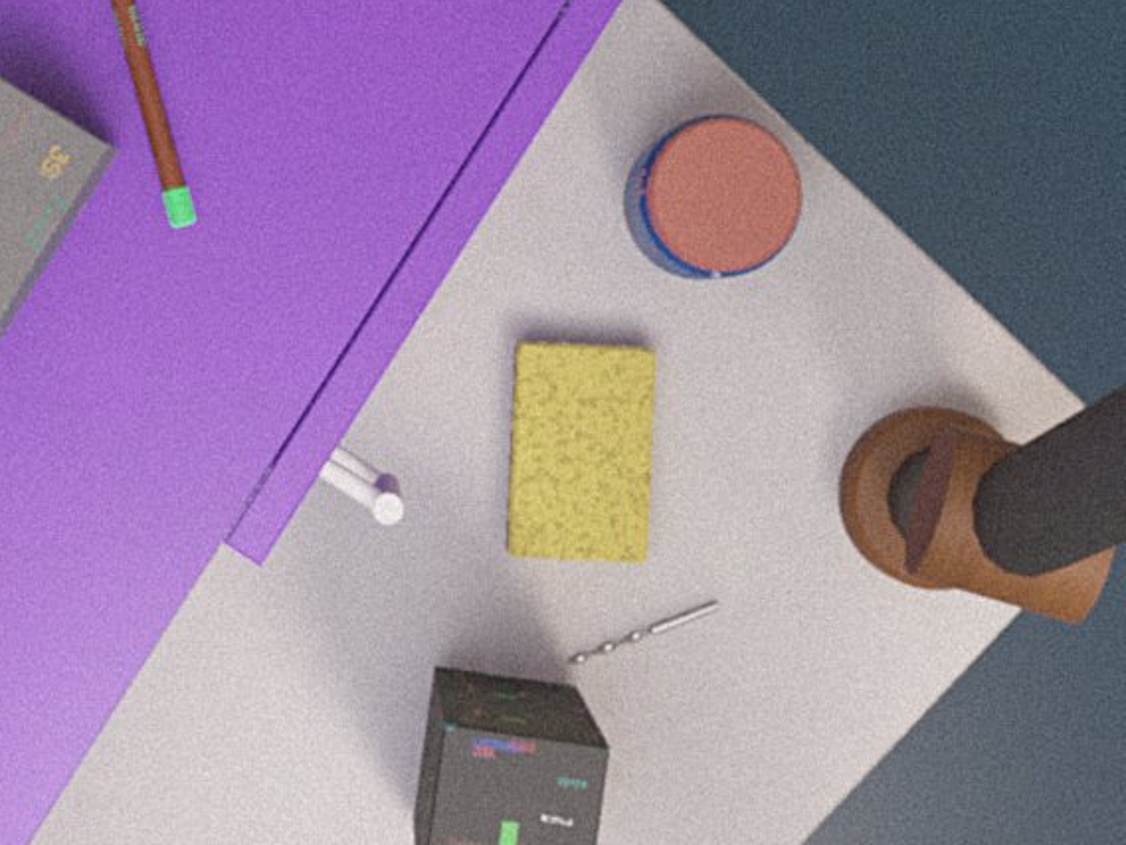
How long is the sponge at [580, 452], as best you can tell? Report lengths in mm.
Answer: I'd put the sponge at [580, 452] at 98 mm.
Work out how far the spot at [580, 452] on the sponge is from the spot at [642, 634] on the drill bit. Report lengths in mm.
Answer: It comes to 93 mm.
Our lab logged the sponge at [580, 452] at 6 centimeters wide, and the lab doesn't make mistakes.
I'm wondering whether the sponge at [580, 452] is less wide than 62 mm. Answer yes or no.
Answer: Yes
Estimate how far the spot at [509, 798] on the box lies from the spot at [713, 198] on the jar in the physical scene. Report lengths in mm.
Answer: It comes to 260 mm.
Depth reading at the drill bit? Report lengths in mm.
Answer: 1304 mm.
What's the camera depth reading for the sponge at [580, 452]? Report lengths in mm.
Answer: It's 1289 mm away.
